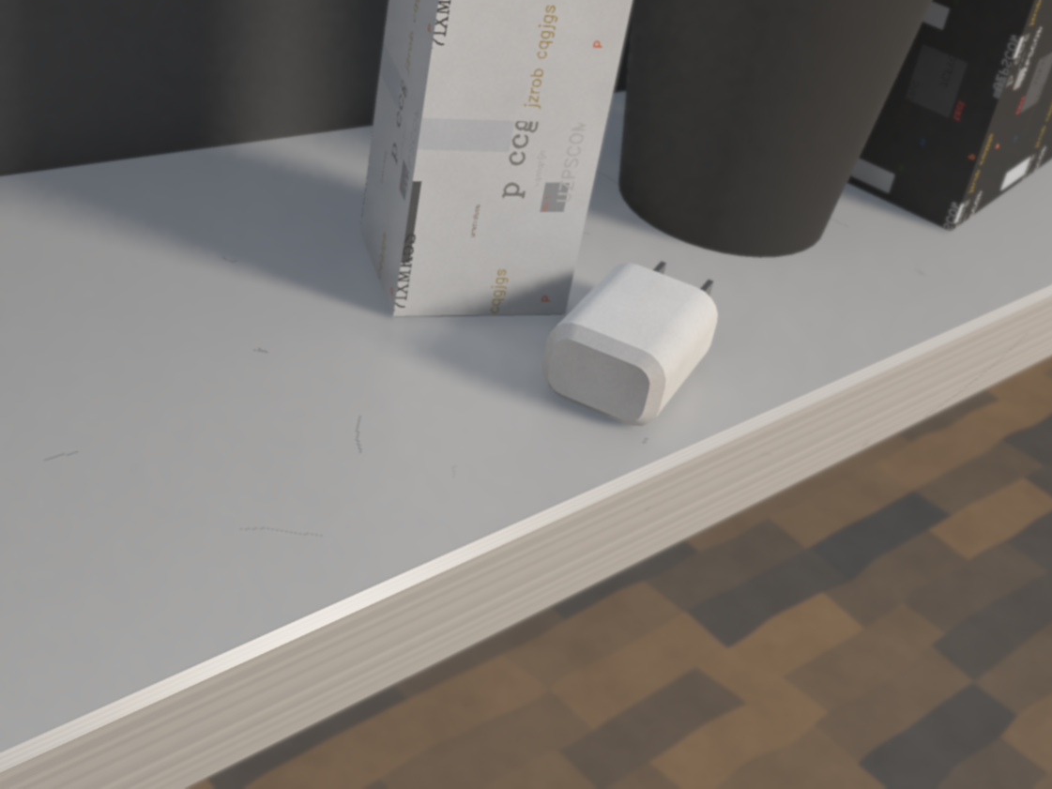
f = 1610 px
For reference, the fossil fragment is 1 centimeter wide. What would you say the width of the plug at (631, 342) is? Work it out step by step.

Depth ≈ 36.2 cm
Opposite edges: (583, 297), (686, 377)
Apparent size = sqrt((686 - 583)^2 + (377 - 297)^2) = 130 px
True size = depth * apparent size / focal length = 36.2 * 130 / 1610 = 2.9 cm
